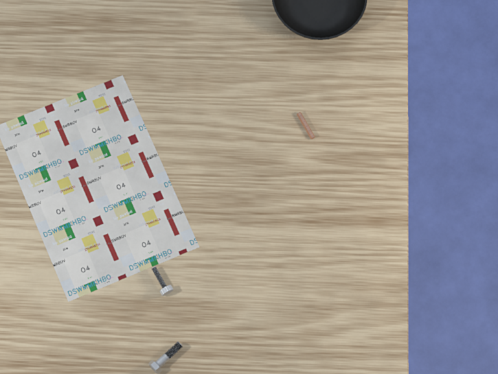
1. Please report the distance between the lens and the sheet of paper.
7.5 ft
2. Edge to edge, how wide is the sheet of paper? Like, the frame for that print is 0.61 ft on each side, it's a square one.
0.7 ft
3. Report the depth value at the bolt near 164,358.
7.2 ft
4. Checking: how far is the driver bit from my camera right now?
7.6 ft
